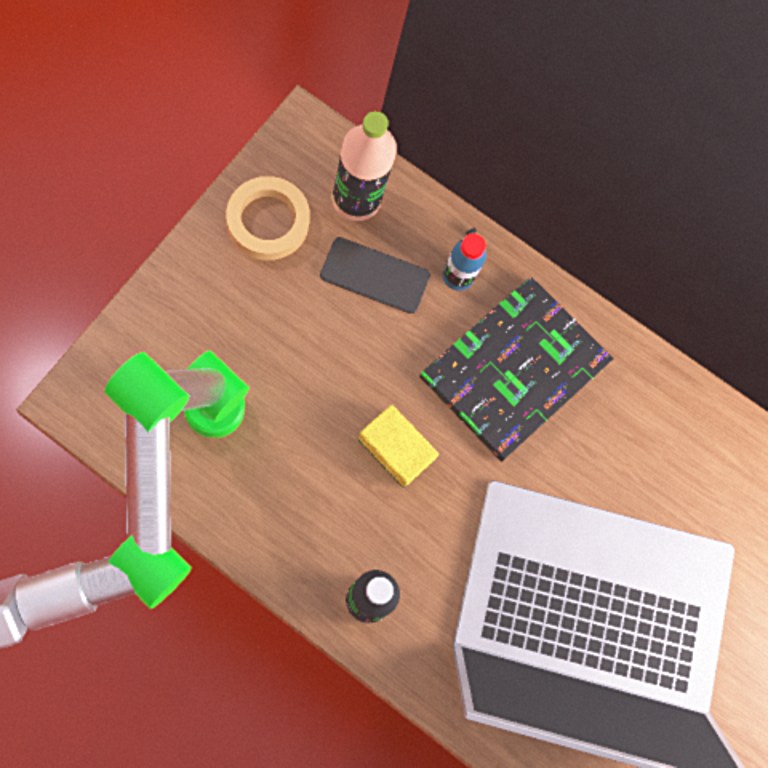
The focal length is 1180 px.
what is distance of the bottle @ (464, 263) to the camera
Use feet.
5
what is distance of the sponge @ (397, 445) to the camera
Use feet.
5
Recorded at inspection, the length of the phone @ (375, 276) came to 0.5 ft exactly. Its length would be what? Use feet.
0.5
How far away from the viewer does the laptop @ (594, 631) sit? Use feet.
5.2
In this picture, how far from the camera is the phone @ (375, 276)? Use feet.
5.7
